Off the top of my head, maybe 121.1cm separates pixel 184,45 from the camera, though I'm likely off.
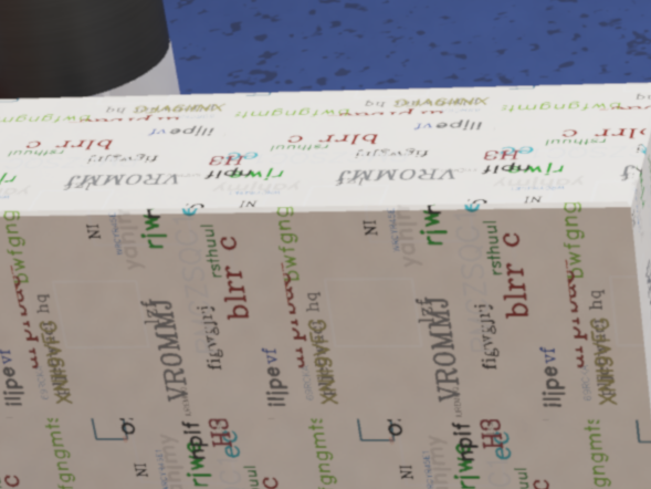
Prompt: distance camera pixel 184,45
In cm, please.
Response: Roughly 139.6cm from the viewpoint.

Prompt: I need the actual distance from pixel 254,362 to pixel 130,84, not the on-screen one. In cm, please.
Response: Looks like 41.1cm.

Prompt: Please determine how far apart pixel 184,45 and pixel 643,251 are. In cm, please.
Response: My estimate is 83.3cm.

